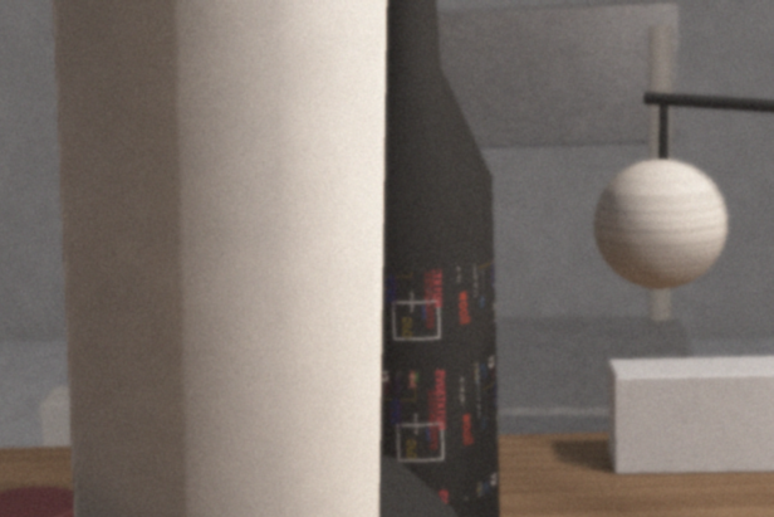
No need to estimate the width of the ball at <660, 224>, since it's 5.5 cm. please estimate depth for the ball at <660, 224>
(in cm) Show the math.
Real span = 5.5 cm (your figure)
Edges: (593, 223), (726, 223)
Span in the image = 726 - 593 = 133 px
Focal length ~ 1540 px
Distance from the camera = focal length * real span / span in the image = 1540 * 5.5 / 133 = 63.7 cm
